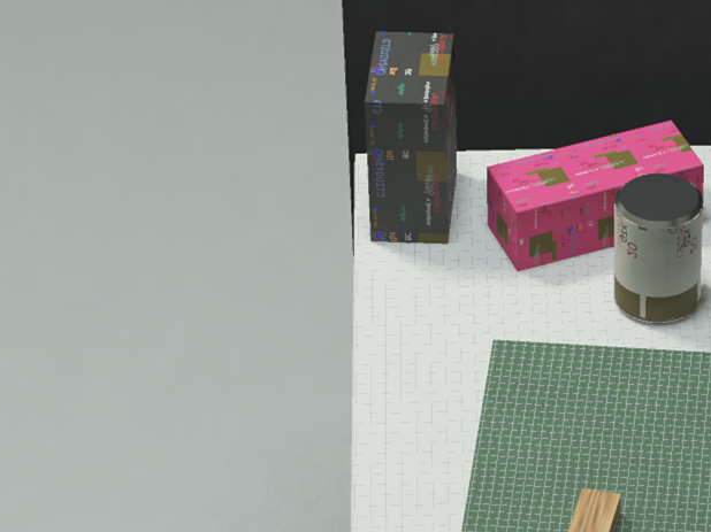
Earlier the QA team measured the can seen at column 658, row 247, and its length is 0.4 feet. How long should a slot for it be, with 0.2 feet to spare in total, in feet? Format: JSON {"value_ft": 0.6}
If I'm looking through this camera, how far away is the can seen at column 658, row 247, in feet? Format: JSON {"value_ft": 9.5}
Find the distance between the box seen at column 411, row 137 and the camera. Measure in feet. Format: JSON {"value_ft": 9.7}
